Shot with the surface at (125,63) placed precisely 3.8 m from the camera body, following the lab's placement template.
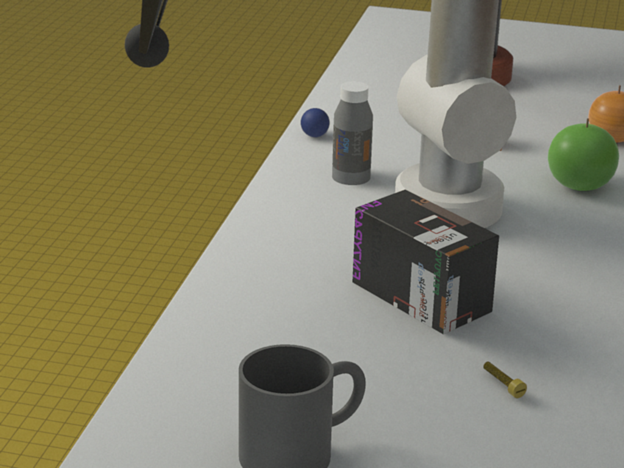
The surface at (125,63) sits 3.8 m from the camera.
